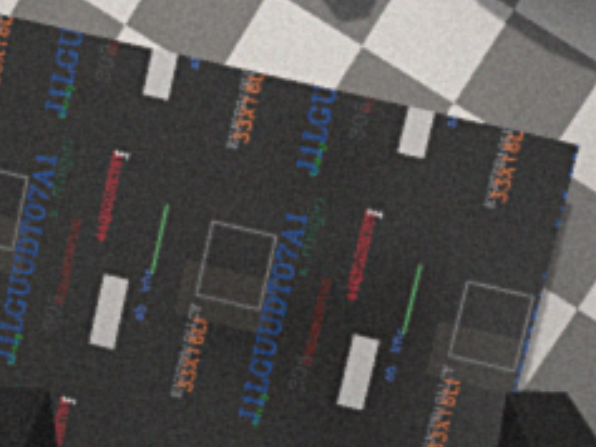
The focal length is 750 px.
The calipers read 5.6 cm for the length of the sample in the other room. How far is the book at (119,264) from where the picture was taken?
18.2 cm, roughly.

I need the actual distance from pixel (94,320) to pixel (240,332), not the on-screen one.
Around 3.6 cm, point to point.

